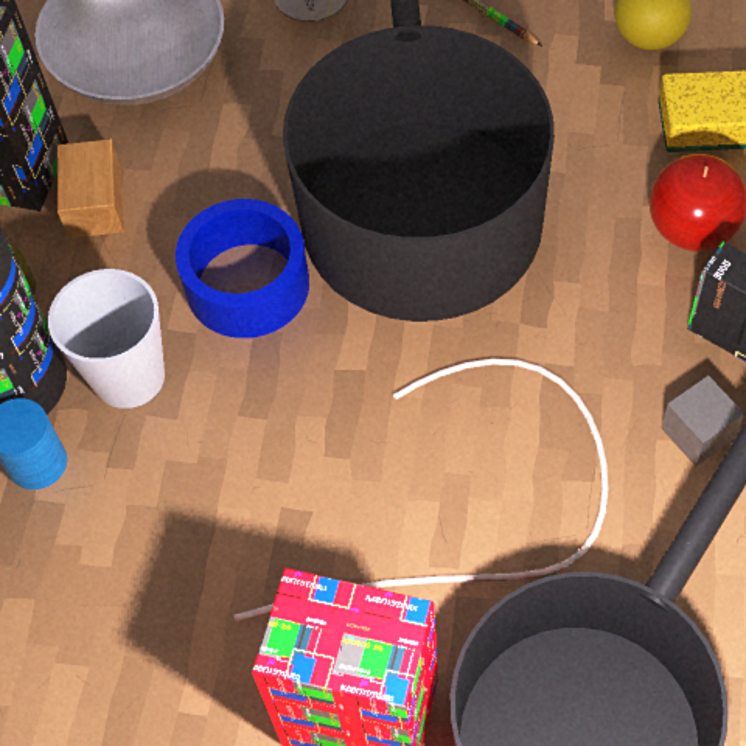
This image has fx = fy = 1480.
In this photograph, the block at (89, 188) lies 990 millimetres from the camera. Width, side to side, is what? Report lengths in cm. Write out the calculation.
Distance = 99.0 cm (as stated)
Endpoints: (58, 190), (121, 187)
Span in pixels = sqrt((121 - 58)**2 + (190 - 187)**2) = 63 px
Actual span = distance * span in pixels / focal length = 99.0 * 63 / 1480 = 4.2 cm
